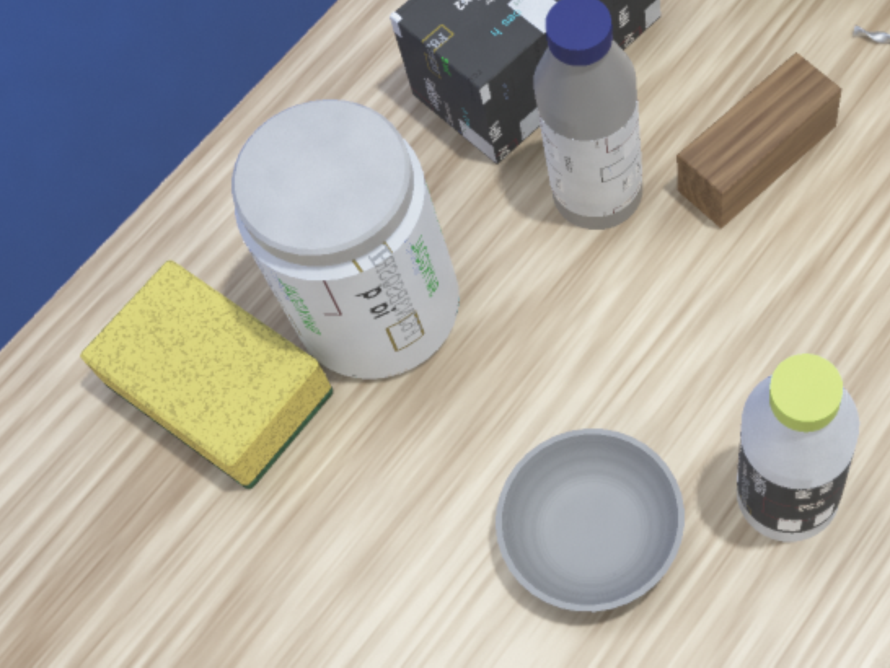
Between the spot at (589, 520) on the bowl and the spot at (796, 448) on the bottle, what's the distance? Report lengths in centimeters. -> 14.4 cm
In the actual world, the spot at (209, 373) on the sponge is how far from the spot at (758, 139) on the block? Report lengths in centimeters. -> 30 cm
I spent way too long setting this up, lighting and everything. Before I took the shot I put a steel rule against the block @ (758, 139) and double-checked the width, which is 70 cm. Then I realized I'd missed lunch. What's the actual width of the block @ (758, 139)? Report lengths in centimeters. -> 70 cm can't be right. It looks like about 4.4 cm.
